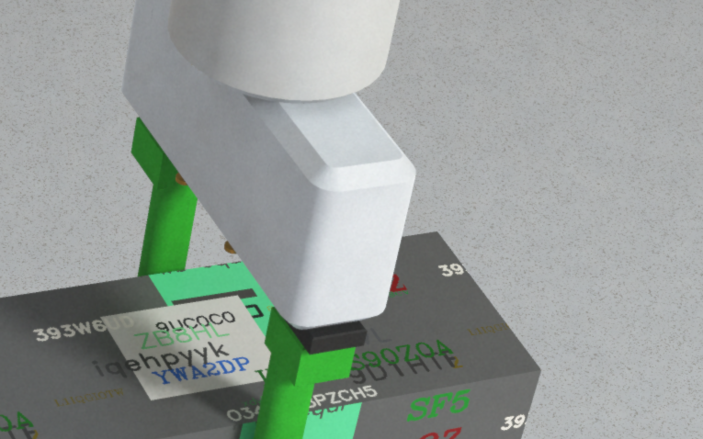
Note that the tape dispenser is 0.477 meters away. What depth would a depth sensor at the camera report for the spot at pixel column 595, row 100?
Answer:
About 1.706 meters from the camera.
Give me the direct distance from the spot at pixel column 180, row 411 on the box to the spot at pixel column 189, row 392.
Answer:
Just about 0.009 meters.
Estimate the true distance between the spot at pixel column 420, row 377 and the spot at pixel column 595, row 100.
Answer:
roughly 0.818 meters
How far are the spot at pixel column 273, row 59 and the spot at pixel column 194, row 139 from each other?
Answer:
About 0.06 meters apart.
